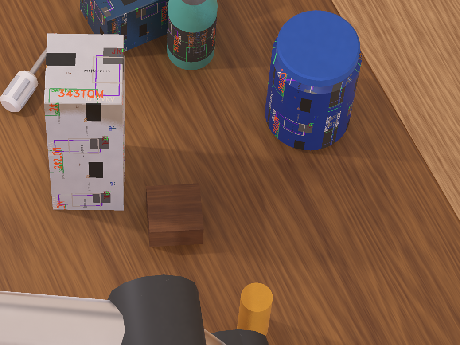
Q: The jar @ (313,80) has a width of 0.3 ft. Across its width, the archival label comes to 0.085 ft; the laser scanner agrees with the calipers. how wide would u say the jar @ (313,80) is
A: 0.3 ft
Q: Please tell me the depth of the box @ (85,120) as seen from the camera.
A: 5.9 ft
